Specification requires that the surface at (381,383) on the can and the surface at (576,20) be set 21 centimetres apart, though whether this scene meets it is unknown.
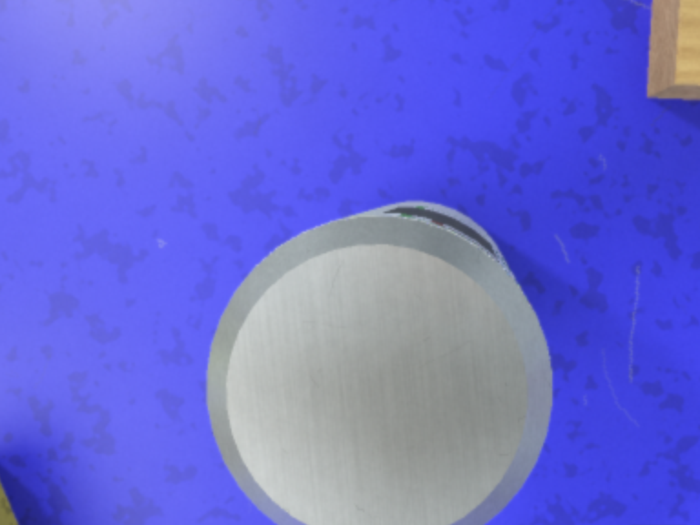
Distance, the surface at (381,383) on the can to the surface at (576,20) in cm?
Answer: Approx. 15.9 cm
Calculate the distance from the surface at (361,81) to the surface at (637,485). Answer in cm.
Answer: Approx. 13.7 cm
